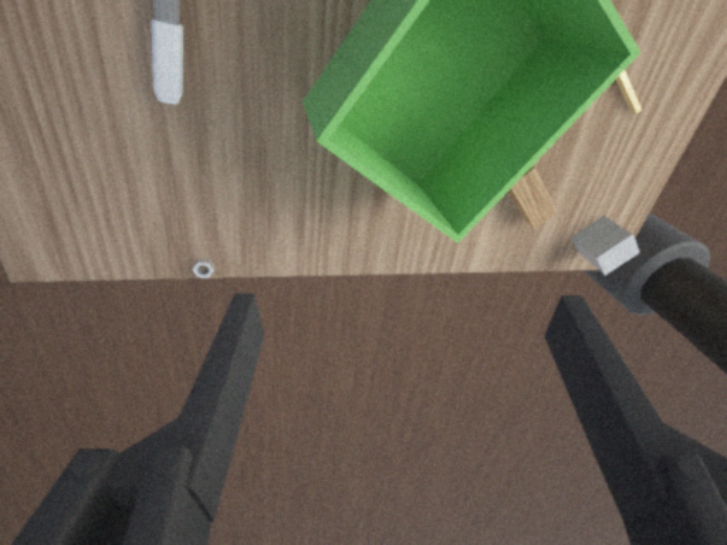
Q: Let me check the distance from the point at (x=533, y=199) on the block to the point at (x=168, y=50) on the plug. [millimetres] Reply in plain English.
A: ~263 millimetres
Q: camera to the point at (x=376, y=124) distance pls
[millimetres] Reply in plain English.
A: Close to 271 millimetres.
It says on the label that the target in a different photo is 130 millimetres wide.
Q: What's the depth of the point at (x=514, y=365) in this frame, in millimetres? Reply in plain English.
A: 2057 millimetres.
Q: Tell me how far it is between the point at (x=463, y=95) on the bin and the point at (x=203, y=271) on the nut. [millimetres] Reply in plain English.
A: ~225 millimetres
